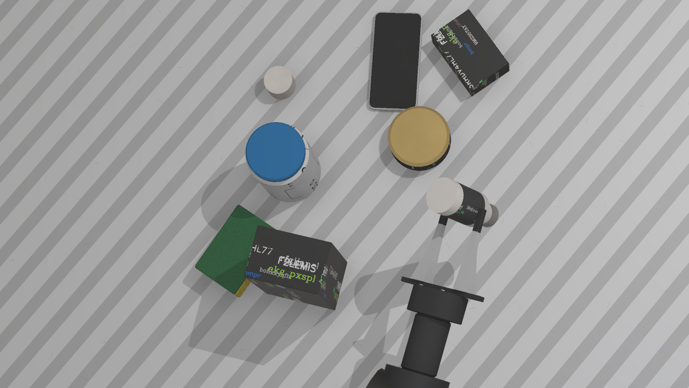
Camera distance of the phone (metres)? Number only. 2.01
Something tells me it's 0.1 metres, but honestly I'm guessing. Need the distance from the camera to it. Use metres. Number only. 2.01
